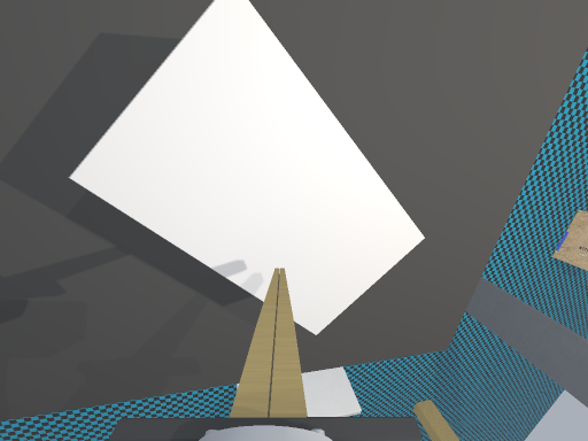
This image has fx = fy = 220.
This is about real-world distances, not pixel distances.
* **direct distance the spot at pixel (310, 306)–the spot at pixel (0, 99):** 0.296 meters
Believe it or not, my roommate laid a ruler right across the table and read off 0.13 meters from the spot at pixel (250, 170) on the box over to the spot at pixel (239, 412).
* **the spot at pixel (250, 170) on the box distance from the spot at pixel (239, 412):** 0.13 meters
